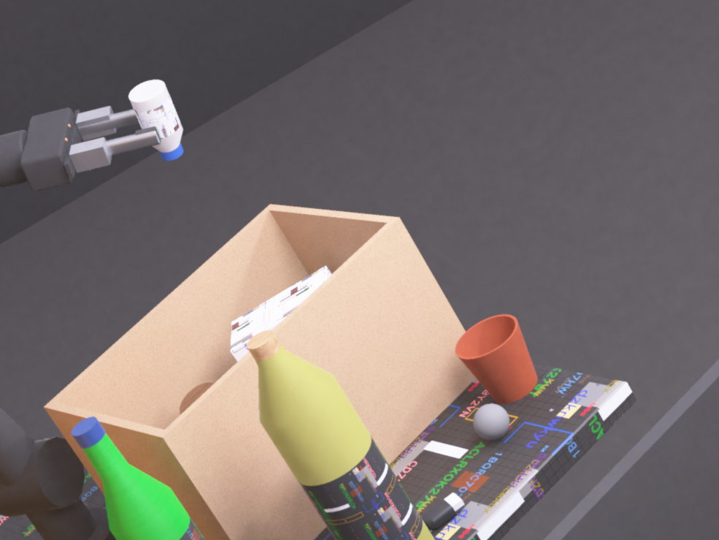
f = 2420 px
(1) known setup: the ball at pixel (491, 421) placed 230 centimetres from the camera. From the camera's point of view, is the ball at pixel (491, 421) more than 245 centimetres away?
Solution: No.
